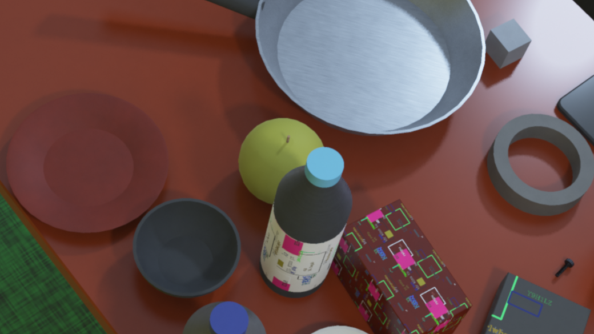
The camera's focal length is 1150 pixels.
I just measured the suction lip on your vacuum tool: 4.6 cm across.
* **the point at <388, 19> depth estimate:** 124.7 cm
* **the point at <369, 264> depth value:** 102.6 cm
